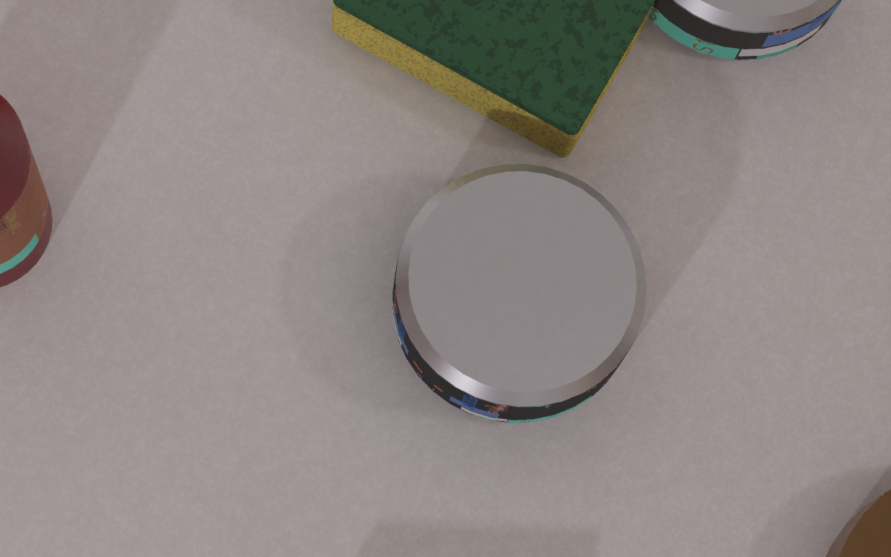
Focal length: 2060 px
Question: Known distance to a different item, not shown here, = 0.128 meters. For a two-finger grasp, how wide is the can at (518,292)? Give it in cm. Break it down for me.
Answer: Depth ≈ 69.2 cm
Edge pixels: (404, 237), (629, 349)
Size in the image = √((629 - 404)² + (349 - 237)²) = 251 px
True size = depth × size in the image / focal length = 69.2 × 251 / 2060 = 8.4 cm
